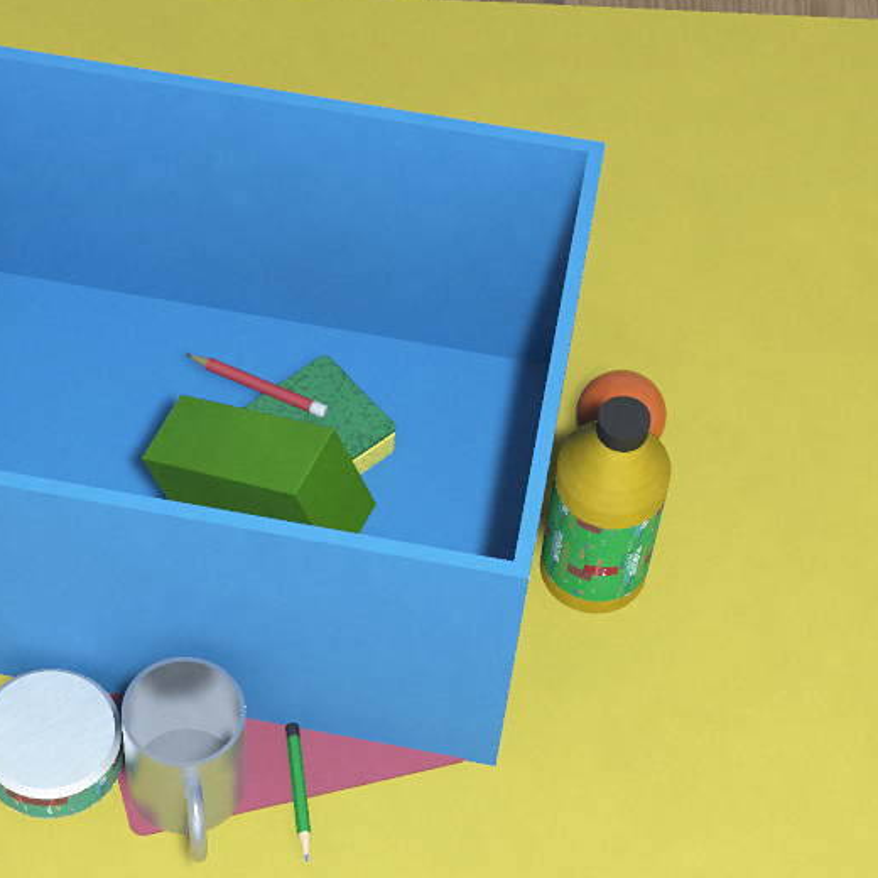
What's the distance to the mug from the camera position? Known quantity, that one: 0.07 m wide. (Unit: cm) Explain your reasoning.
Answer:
True size ≈ 7.0 cm, as given
Endpoints: (125, 759), (243, 759)
Size in pixels = 243 - 125 = 118 px
Focal length ≈ 2750 px
Distance from the camera = focal length * true size / size in pixels = 2750 * 7.0 / 118 = 163.1 cm
